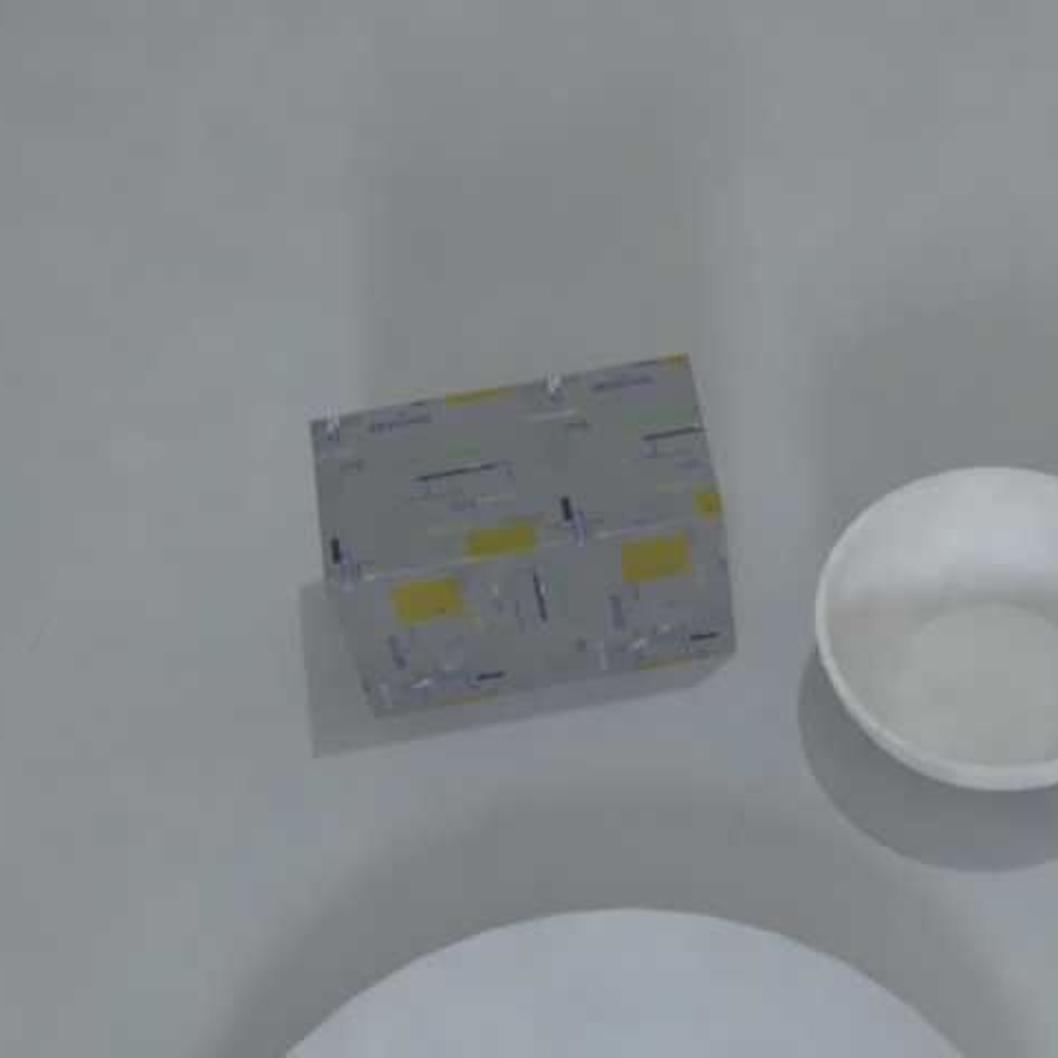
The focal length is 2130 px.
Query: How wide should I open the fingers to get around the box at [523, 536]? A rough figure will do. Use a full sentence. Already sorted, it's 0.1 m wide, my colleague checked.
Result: For the box at [523, 536], the width is 0.1 m.
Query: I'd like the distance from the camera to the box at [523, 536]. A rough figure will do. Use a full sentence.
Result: The depth of the box at [523, 536] is 0.53 m.
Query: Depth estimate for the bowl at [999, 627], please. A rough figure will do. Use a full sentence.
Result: The bowl at [999, 627] sits 0.58 m from the camera.
